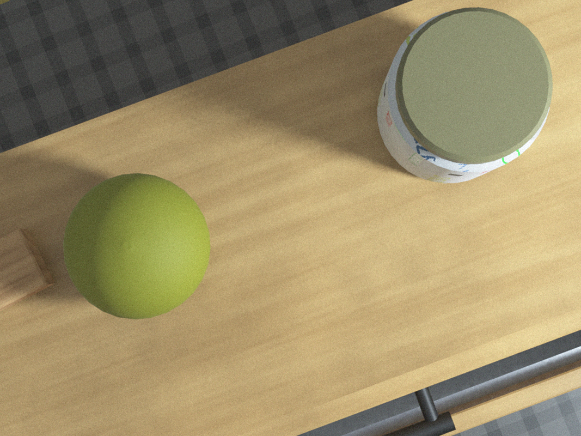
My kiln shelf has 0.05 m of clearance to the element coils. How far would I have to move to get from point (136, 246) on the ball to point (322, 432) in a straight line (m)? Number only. 0.341
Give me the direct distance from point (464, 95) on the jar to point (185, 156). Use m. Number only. 0.167
